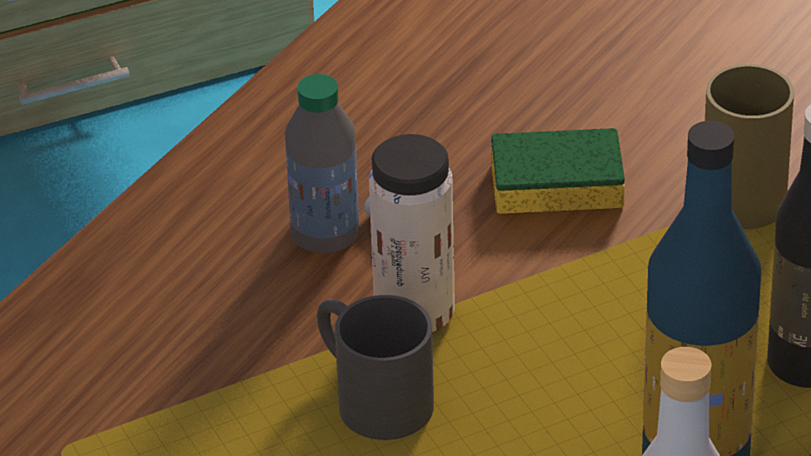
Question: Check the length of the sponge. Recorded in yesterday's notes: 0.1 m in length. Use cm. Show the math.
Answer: Real size ≈ 10.0 cm (given)
Answer: 10.0 cm
